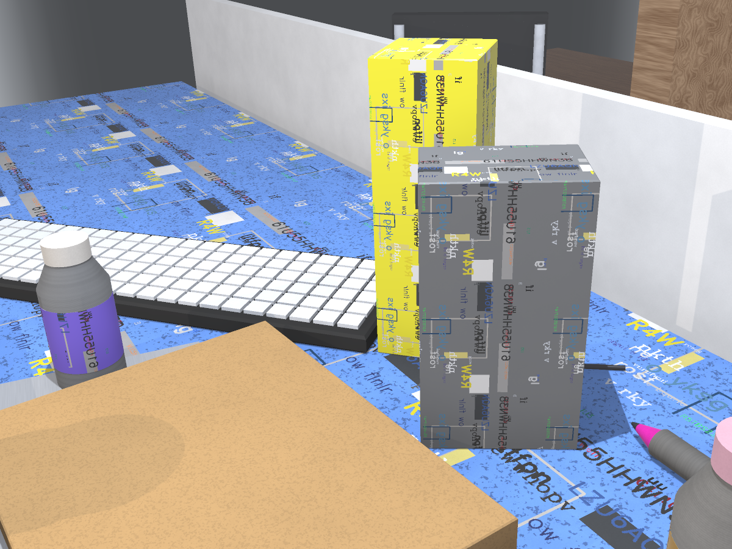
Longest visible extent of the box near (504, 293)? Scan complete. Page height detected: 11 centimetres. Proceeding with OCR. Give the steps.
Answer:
Depth ~ 47.0 cm
Endpoints: (509, 145), (509, 448)
Apparent size = 448 - 145 = 303 px
Focal length ~ 820 px
Real size = depth * apparent size / focal length = 47.0 * 303 / 820 = 17.4 cm
